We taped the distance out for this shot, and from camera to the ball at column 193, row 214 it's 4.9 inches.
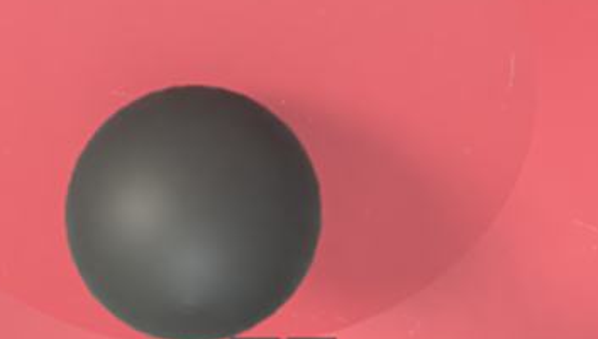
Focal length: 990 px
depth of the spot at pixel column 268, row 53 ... 5.8 inches
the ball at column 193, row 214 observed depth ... 4.9 inches
